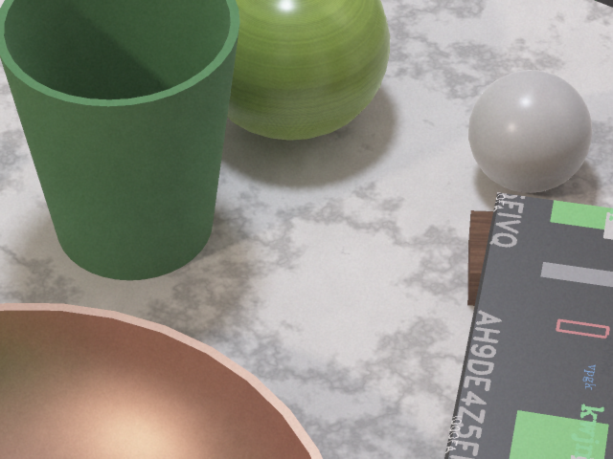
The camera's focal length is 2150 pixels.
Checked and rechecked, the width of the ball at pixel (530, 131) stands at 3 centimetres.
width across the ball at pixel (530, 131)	3 centimetres
